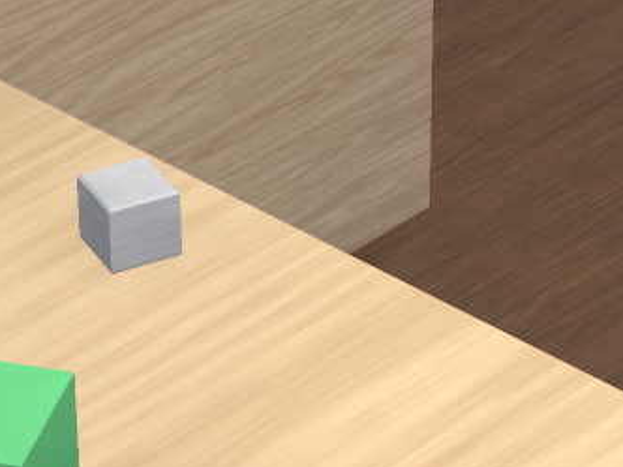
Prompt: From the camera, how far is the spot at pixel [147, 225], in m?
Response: 1.114

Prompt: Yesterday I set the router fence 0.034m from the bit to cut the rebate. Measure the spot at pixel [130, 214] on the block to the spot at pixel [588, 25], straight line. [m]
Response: 1.776

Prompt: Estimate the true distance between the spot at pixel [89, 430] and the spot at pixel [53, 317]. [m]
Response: 0.065

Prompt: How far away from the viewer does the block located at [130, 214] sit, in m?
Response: 1.108

